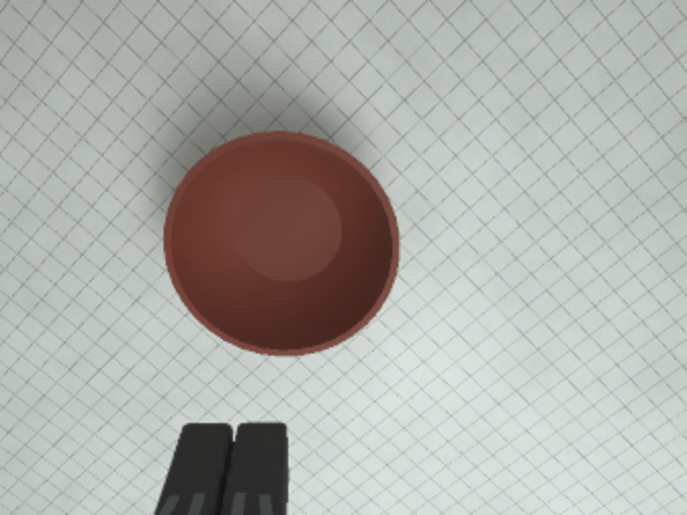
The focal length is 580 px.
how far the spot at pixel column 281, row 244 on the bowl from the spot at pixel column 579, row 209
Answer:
12.7cm
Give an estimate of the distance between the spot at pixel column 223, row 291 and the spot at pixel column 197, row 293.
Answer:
1.4cm
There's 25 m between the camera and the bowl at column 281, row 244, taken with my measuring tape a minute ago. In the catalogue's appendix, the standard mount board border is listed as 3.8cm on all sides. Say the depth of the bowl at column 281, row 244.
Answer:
I think there's been a mix-up: it looks like 25cm, not 25 m.
